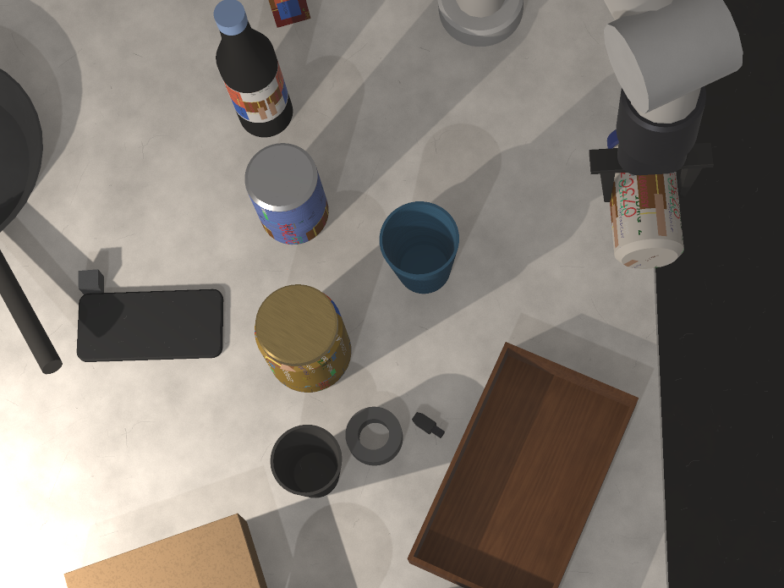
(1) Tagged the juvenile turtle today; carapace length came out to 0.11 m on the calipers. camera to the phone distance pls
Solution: Roughly 1.62 m
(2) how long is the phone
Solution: Roughly 0.15 m
